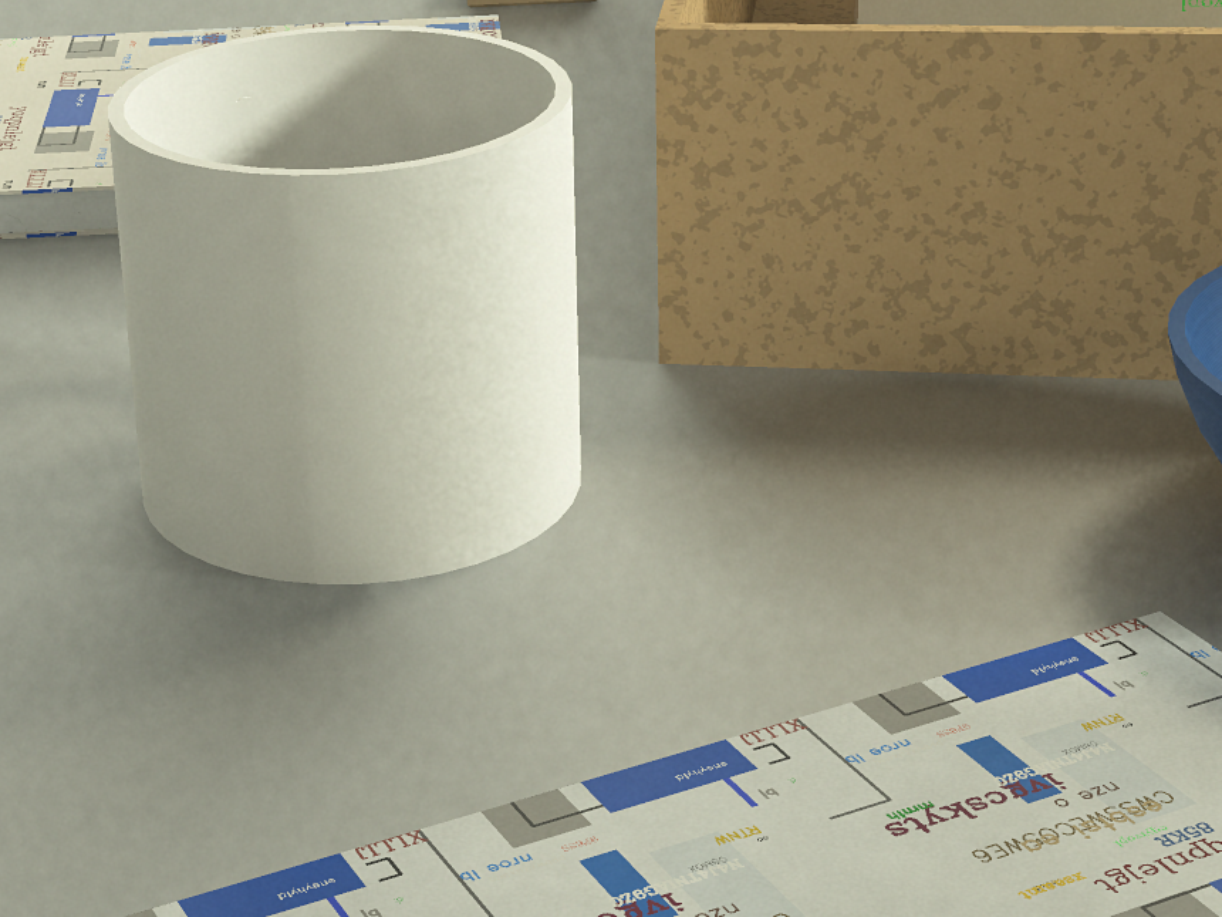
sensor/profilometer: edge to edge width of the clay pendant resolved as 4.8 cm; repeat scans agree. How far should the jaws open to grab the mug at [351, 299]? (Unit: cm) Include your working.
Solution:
Depth ≈ 51.9 cm
Edges: (125, 310), (576, 299)
Apparent size = √((576 - 125)² + (310 - 299)²) = 451 px
Focal length ≈ 2770 px
Real size = depth · apparent size / focal length = 51.9 · 451 / 2770 = 8.5 cm
